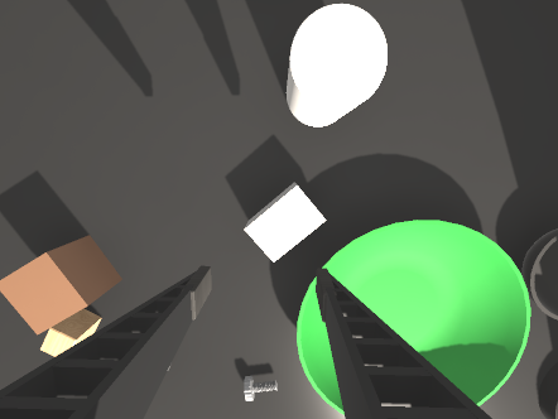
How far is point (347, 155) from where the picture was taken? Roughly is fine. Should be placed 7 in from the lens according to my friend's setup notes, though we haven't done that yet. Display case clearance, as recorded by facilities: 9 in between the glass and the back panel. 9 in from the camera.
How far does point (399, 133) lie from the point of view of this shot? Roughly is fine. Close to 9 in.
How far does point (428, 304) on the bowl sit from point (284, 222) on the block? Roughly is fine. Somewhere around 6 in.
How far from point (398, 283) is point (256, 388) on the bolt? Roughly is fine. Roughly 6 in in a straight line.
